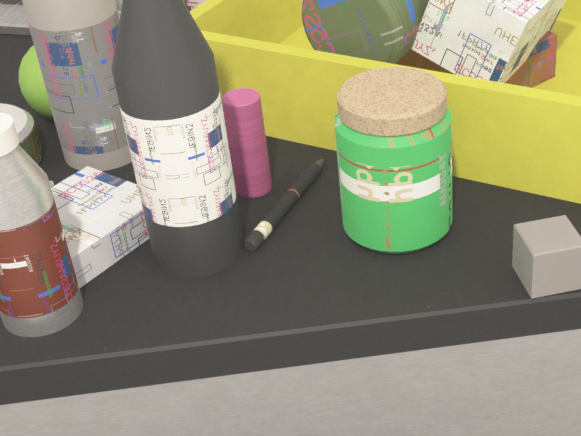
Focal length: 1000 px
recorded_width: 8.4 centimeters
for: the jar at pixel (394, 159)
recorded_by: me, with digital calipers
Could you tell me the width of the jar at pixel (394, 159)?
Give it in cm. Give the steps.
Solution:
Actual size = 8.4 cm (your figure)
There's nothing to calculate: the width is 8.4 cm.
